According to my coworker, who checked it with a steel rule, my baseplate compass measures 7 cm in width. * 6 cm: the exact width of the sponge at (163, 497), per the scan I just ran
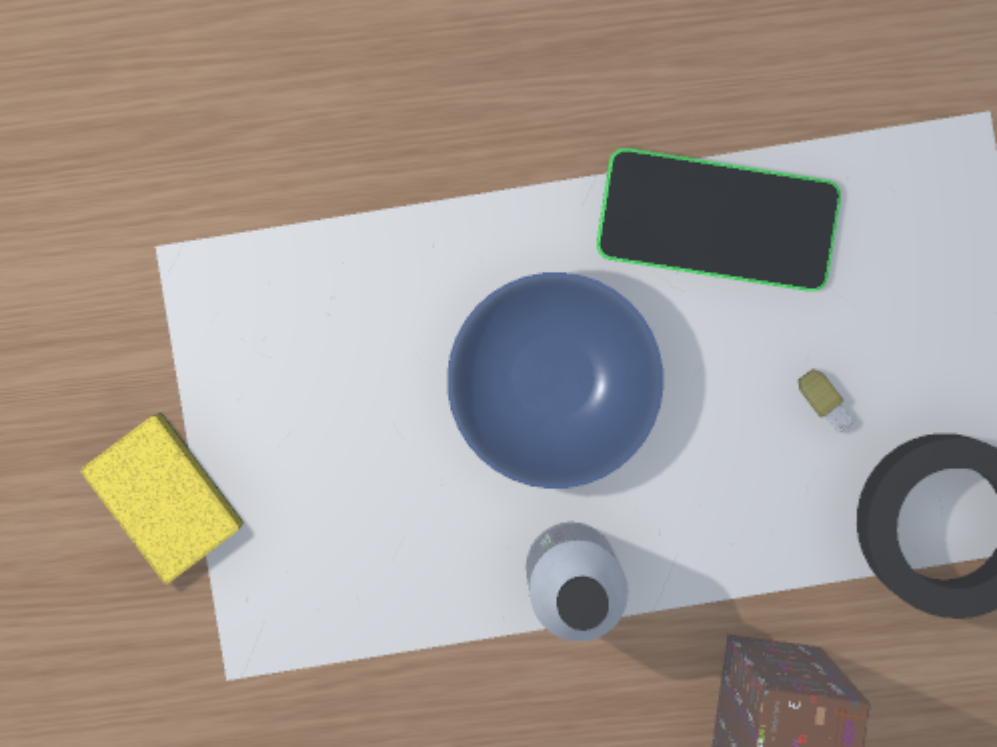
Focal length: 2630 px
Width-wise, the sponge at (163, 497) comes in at 6 cm.
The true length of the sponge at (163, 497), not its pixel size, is 9 cm.
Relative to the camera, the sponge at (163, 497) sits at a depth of 161 cm.
